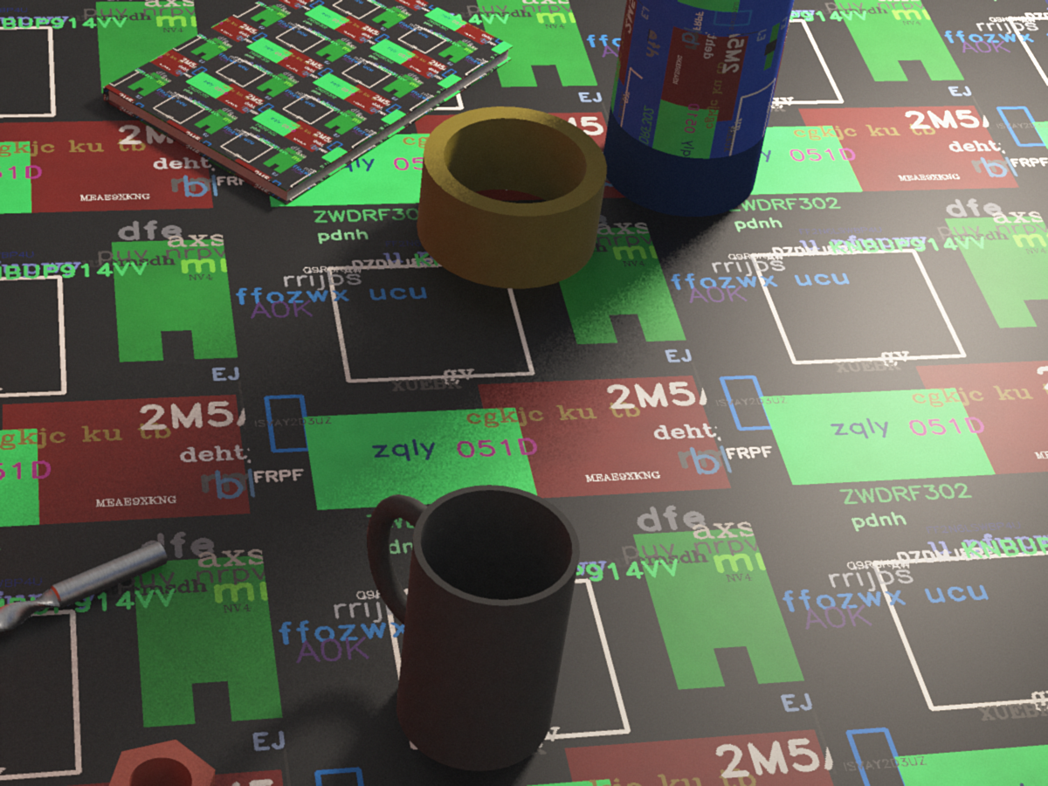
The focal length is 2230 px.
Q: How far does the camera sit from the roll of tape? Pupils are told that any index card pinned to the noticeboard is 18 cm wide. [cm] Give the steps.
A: Real size ~ 9.5 cm
Opposite edges: (420, 187), (600, 208)
Apparent size = sqrt((600 - 420)**2 + (208 - 187)**2) = 181 px
Distance = focal length * real size / apparent size = 2230 * 9.5 / 181 = 117.0 cm
